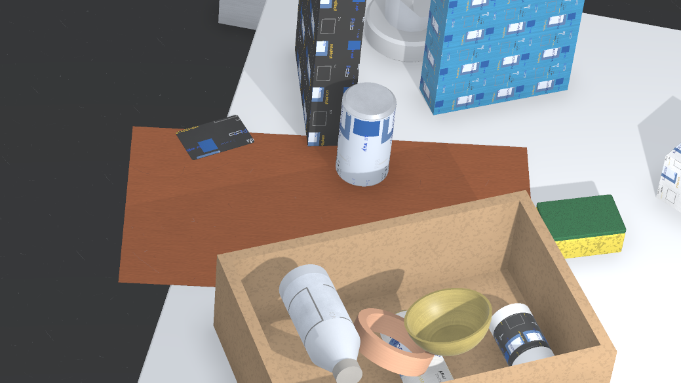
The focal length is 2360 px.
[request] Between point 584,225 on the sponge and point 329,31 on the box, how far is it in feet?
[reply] 1.3
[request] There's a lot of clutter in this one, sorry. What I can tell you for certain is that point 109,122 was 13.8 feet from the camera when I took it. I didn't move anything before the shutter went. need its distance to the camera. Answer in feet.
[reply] 13.8
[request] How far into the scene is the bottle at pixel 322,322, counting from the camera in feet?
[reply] 8.4
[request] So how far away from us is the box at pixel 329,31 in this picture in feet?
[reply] 9.3
